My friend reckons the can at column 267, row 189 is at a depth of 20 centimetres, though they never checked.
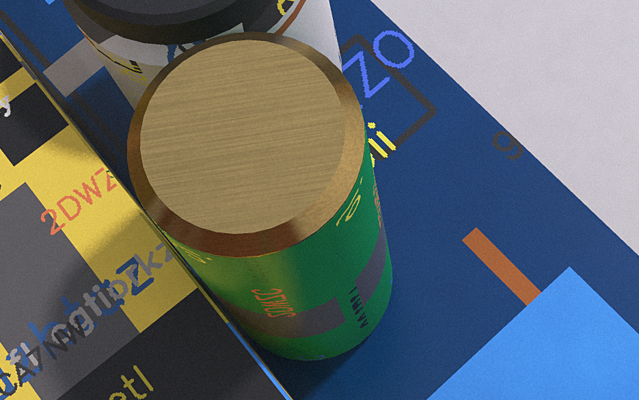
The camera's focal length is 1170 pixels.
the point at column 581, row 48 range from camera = 128 centimetres.
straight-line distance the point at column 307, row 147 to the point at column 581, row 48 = 108 centimetres.
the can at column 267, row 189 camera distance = 25 centimetres.
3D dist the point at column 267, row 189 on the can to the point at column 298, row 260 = 2 centimetres.
